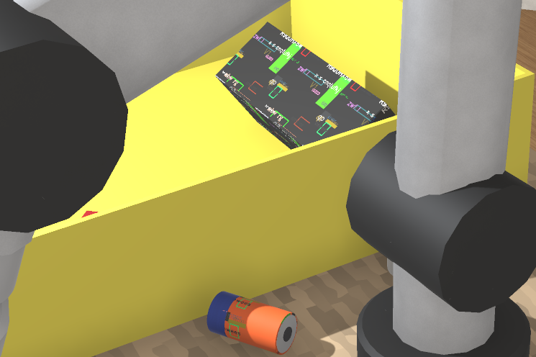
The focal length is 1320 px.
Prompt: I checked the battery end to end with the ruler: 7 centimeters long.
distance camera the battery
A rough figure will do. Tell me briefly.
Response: The camera is 102 centimeters from the battery.

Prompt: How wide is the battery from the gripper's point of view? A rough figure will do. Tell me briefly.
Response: 3 centimeters wide.

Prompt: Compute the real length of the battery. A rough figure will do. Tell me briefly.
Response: 7 centimeters, as you mentioned.

